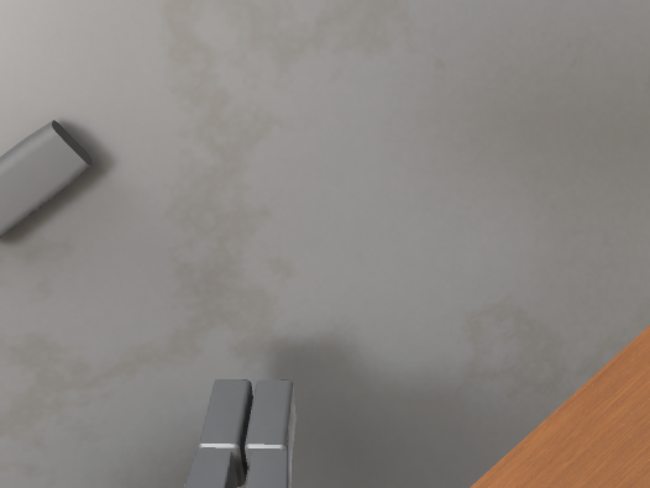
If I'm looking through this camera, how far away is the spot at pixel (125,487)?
Approximately 15.6 cm.
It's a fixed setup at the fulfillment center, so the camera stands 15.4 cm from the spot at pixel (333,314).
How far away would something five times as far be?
77 cm.
